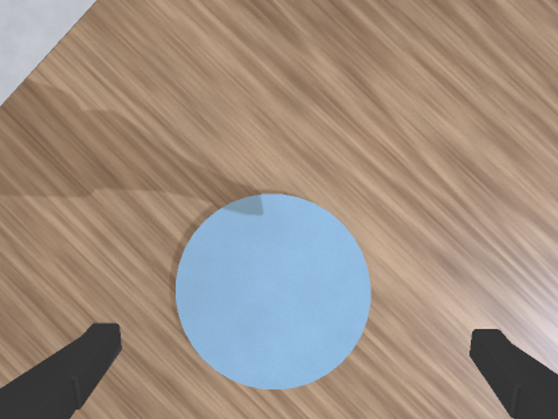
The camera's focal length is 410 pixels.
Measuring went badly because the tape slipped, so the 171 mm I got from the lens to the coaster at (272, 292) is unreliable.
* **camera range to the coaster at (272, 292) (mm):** 189
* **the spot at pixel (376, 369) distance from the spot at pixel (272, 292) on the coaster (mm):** 59
